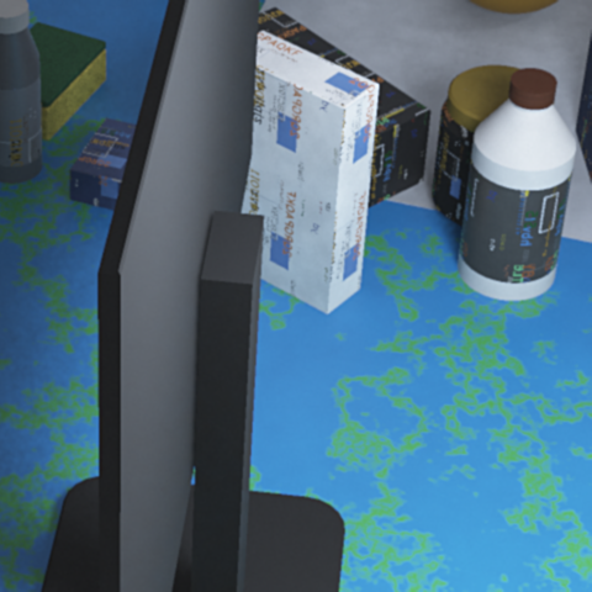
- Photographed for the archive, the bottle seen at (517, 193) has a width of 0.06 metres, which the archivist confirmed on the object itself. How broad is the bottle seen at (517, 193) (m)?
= 0.06
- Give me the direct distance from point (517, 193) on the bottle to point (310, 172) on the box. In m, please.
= 0.13
